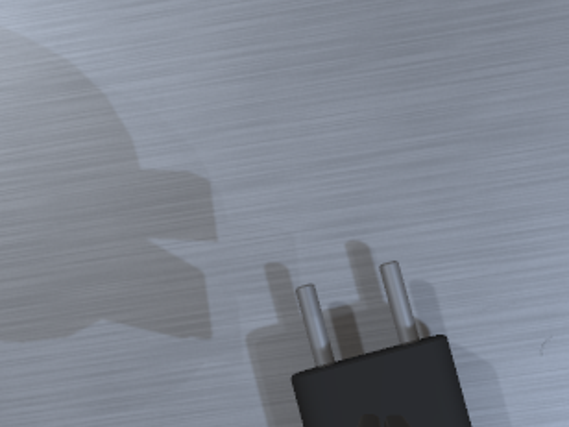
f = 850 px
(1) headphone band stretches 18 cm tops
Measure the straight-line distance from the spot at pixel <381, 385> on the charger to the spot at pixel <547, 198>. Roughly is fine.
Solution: 6 cm
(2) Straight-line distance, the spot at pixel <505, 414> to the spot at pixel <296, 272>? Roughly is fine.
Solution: 6 cm
